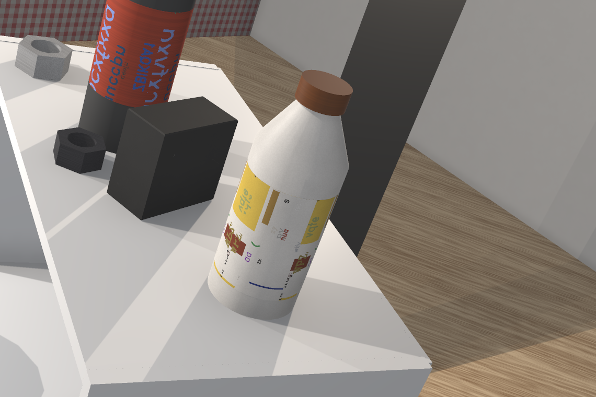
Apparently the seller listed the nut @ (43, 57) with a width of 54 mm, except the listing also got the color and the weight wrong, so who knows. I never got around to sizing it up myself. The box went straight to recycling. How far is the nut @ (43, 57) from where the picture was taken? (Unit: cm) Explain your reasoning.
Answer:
Physical size: about 4.2 cm
Edges: (16, 53), (69, 62)
Size in pixels = sqrt((69 - 16)^2 + (62 - 53)^2) = 54 px
Focal length: about 900 px
Depth = focal length * physical size / size in pixels = 900 * 4.2 / 54 = 70.0 cm
